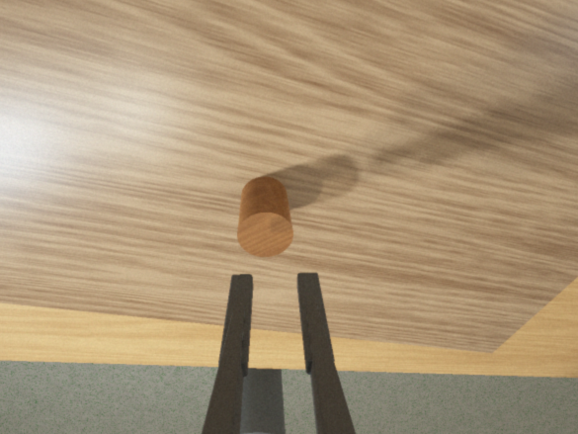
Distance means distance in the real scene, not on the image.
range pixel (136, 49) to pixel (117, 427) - 2.772 m
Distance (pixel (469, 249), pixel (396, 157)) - 0.116 m
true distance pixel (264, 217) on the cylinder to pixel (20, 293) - 0.224 m
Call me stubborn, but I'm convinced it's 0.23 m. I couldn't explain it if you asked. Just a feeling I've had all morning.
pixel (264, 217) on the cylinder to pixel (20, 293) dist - 0.224 m
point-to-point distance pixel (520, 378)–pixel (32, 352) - 2.86 m
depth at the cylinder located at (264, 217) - 0.153 m
